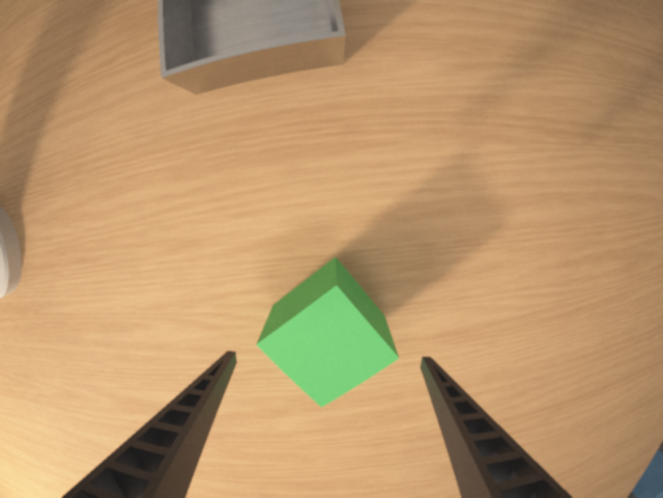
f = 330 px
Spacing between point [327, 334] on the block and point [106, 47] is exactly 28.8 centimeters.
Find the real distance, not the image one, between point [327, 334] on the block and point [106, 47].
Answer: 28.8 centimeters
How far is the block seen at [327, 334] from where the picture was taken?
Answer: The camera is 18.6 centimeters from the block seen at [327, 334].
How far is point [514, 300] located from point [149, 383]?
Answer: 34.1 centimeters
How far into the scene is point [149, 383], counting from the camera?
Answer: That's 27 centimeters.
